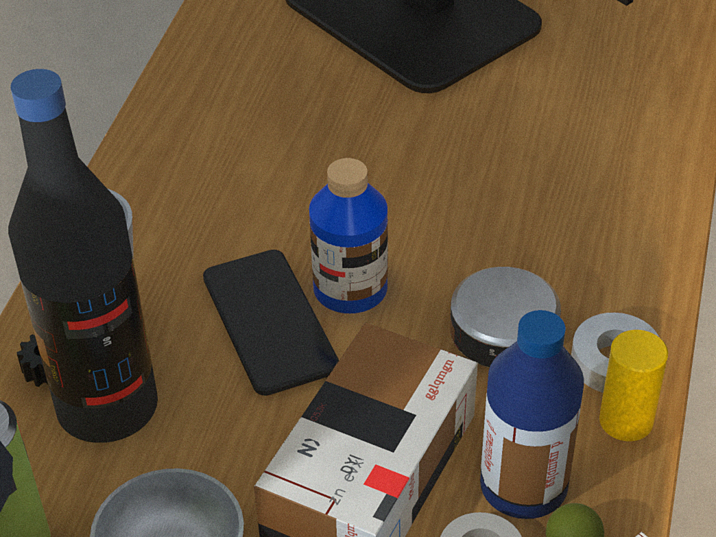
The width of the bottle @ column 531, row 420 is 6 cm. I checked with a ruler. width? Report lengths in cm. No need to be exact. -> 6 cm
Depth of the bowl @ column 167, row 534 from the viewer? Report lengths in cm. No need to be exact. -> The camera is 99 cm from the bowl @ column 167, row 534.
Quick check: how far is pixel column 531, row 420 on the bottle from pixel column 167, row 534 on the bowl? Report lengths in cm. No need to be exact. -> I get 26 cm.
